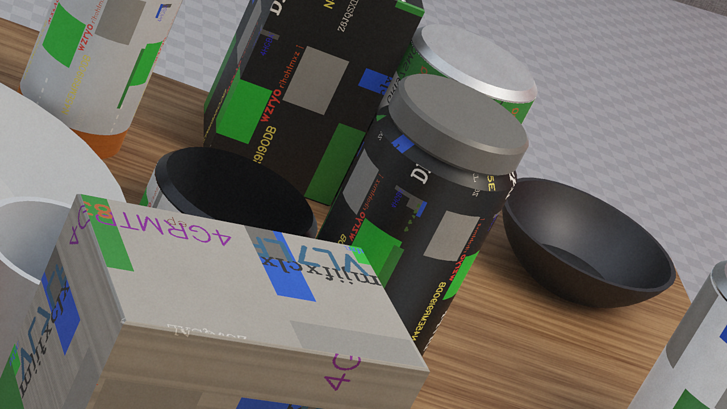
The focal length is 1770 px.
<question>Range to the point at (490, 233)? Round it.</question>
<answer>103 cm.</answer>
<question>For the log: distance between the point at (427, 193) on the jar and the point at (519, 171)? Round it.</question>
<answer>204 cm.</answer>
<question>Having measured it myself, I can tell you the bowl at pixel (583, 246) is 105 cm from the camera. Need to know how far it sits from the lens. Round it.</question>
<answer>105 cm.</answer>
